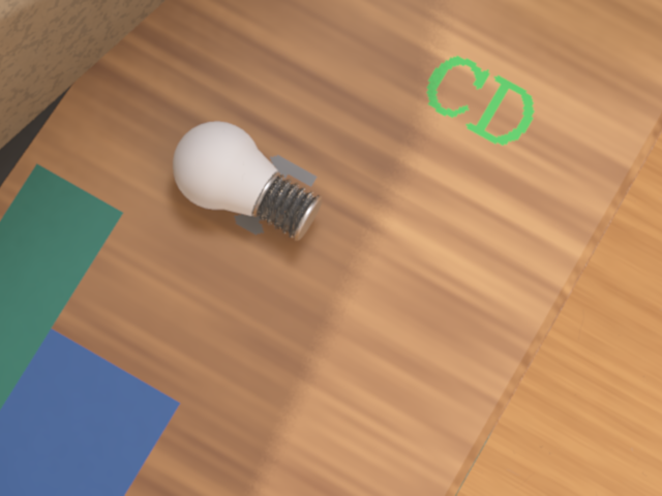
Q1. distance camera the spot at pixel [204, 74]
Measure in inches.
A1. 18.9

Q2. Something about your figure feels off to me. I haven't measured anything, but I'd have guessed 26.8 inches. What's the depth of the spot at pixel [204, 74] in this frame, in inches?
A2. 18.9

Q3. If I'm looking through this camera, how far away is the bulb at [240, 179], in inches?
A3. 17.9

